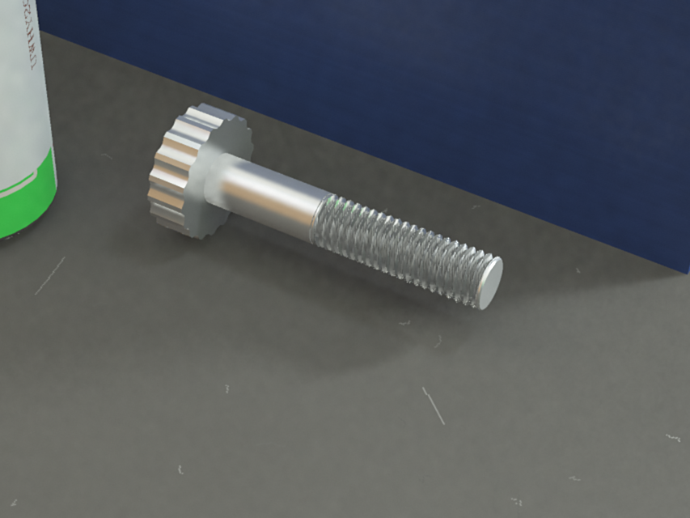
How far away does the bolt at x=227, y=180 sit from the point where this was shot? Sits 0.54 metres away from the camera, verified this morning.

No need to estimate: it's 0.54 metres.

